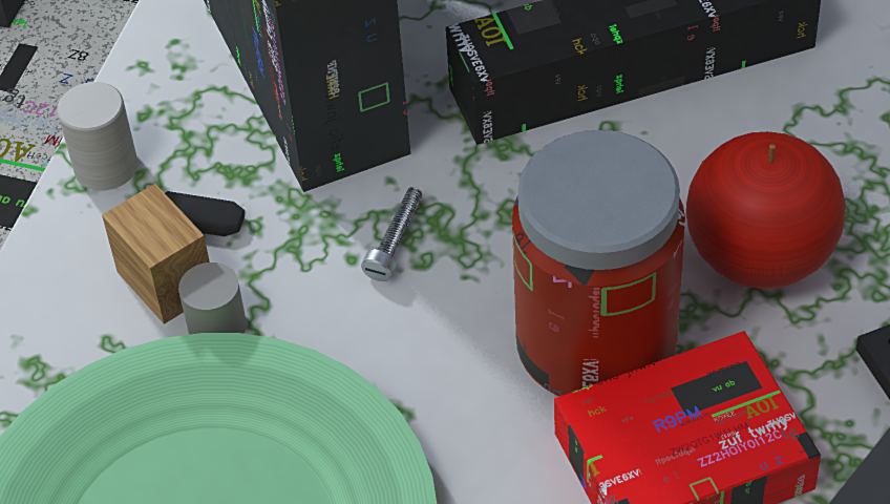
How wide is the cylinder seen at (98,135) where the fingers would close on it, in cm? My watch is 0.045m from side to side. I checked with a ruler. 3.1
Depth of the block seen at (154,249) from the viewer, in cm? 95.6
